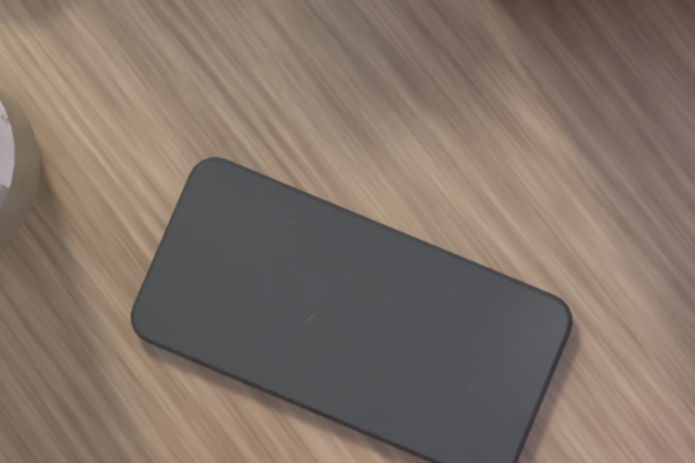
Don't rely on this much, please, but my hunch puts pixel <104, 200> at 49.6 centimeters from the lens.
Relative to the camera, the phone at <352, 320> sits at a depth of 75.9 centimeters.
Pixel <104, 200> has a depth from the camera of 77.7 centimeters.
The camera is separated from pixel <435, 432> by 75.3 centimeters.
